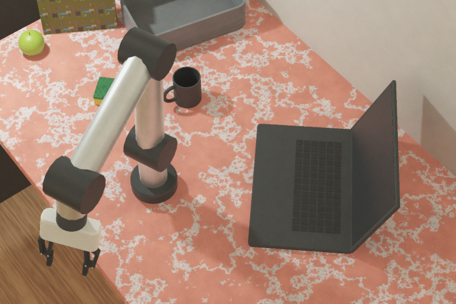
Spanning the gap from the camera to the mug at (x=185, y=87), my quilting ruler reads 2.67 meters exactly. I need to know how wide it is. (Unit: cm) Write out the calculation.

Distance = 267.0 cm (your figure)
Edges: (169, 87), (200, 87)
Span in the image = 200 - 169 = 31 px
Focal length ≈ 1050 px
Actual span = distance × span in the image / focal length = 267.0 × 31 / 1050 = 7.9 cm
